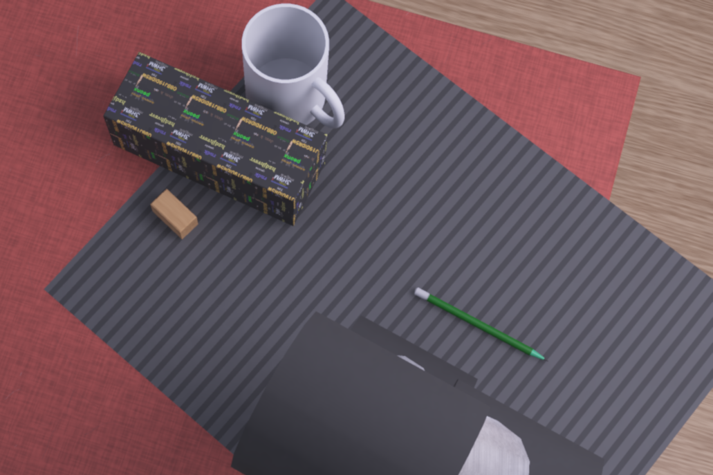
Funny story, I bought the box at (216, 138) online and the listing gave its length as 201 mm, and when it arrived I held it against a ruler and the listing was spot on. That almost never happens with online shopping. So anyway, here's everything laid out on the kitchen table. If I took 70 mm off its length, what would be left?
That would be 131 mm.
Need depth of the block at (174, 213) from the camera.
1174 mm.
